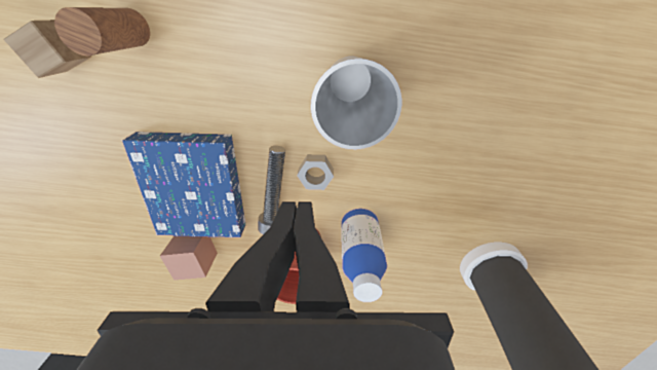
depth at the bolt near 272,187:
36 cm
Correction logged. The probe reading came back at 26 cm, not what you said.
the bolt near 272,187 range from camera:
26 cm
